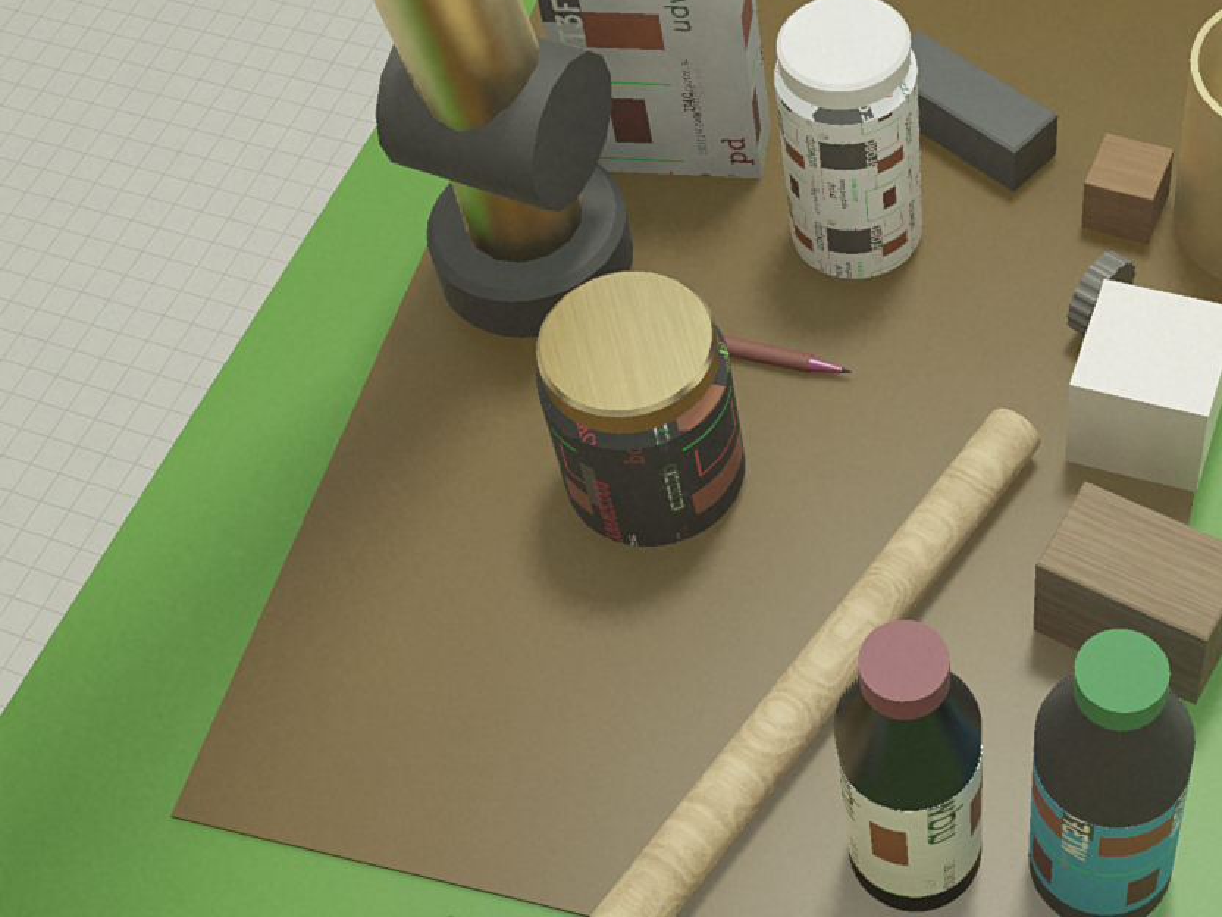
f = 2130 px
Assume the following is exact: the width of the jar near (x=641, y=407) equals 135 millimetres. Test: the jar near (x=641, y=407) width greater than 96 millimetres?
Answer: Yes
